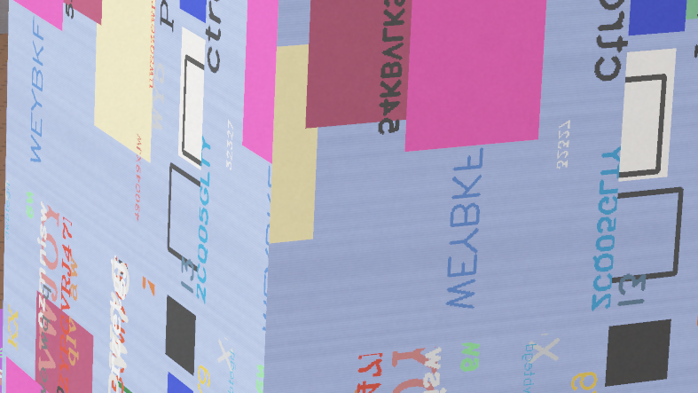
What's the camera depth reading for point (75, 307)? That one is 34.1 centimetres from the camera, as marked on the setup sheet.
The distance between the lens and point (75, 307) is 34.1 centimetres.
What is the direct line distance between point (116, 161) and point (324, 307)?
The direct distance between point (116, 161) and point (324, 307) works out to 3.3 centimetres.
